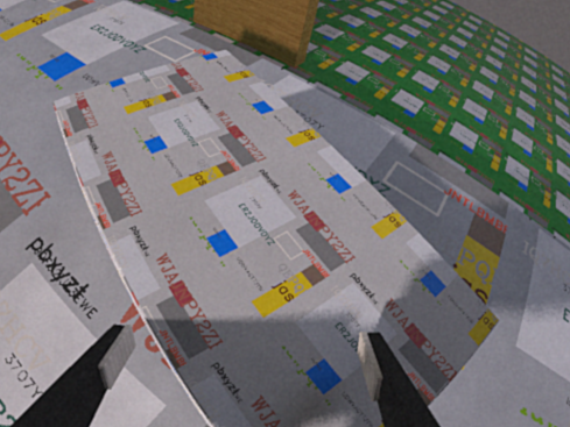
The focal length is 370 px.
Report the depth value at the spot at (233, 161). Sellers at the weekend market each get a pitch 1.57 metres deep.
Close to 0.169 metres.

